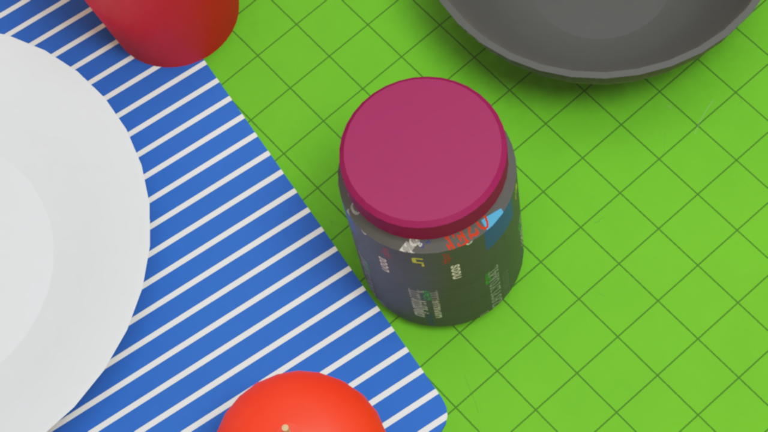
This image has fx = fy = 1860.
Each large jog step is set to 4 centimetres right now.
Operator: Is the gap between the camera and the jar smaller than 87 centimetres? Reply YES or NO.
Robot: YES
